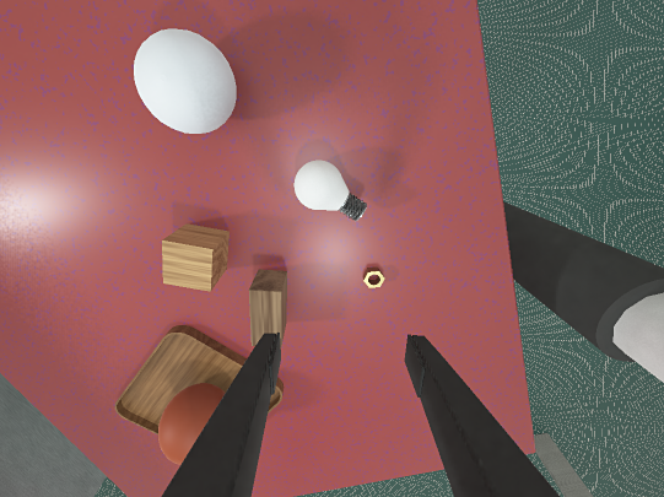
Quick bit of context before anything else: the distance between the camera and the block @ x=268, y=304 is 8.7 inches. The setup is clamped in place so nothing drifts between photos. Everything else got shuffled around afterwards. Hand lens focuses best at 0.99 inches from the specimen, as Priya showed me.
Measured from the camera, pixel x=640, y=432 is 65.6 inches away.
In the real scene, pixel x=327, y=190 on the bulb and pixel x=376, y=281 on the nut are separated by 4.1 inches, point to point.
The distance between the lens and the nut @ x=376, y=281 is 9.8 inches.
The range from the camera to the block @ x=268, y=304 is 8.7 inches.
